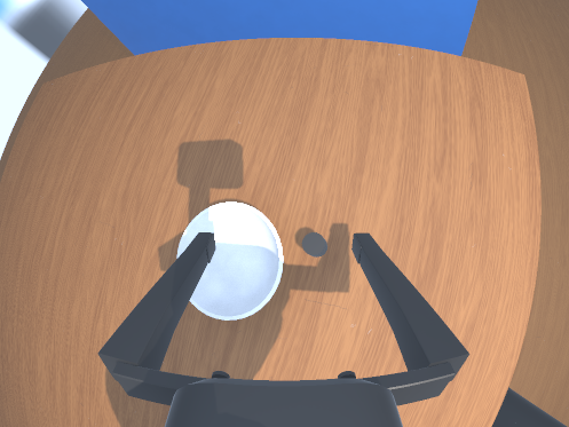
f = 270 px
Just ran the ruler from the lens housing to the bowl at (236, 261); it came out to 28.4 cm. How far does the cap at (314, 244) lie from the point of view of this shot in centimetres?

roughly 24.7 cm

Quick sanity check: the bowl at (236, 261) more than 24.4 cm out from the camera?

yes

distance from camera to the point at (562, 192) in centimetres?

roughly 94.5 cm

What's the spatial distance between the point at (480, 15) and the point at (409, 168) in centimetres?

roughly 223 cm

